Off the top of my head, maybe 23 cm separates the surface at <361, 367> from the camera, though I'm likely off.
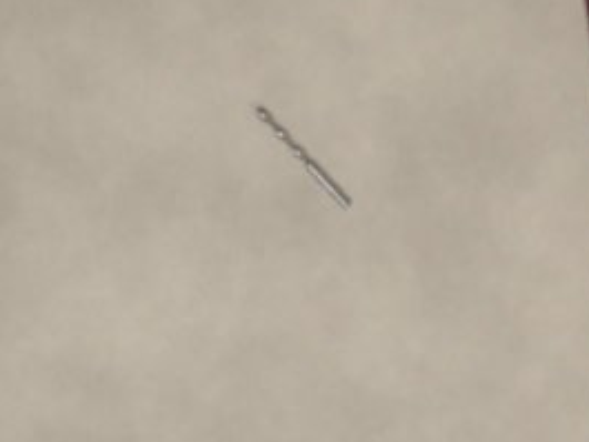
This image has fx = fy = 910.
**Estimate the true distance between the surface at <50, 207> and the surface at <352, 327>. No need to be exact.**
14 cm

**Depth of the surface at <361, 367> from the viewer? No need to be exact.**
41 cm

